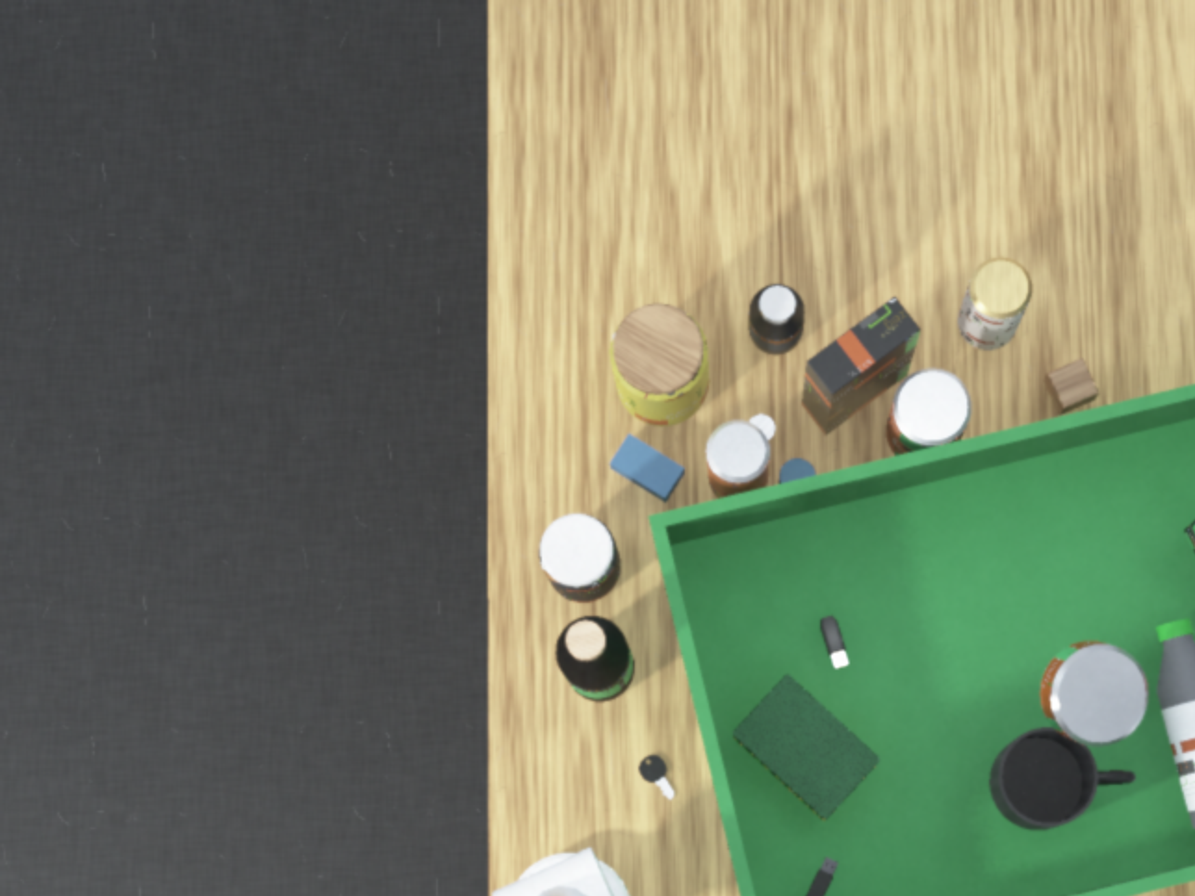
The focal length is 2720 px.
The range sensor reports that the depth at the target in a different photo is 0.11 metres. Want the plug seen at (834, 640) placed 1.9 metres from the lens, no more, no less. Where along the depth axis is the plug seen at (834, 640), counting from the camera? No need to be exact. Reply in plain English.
The distance between the lens and the plug seen at (834, 640) is 2.4 metres.
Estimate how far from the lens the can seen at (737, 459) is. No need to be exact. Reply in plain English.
The camera is separated from the can seen at (737, 459) by 2.3 metres.
